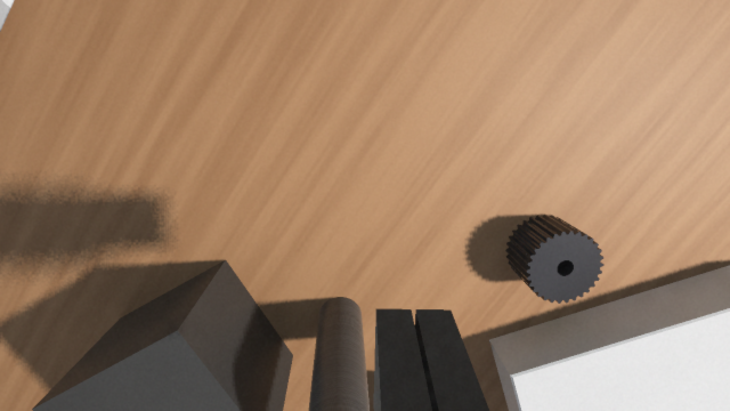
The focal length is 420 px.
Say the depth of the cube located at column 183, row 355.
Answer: around 0.131 metres
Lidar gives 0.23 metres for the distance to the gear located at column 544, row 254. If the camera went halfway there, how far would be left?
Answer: 0.115 metres
